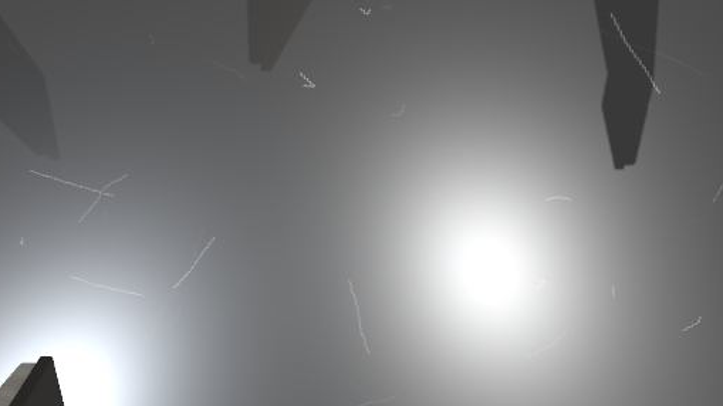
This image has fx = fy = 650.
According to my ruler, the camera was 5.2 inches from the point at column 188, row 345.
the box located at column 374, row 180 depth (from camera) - 4.5 inches
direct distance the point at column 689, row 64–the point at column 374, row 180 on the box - 2.2 inches
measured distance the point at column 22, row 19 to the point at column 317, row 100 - 1.9 inches
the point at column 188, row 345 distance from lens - 5.2 inches
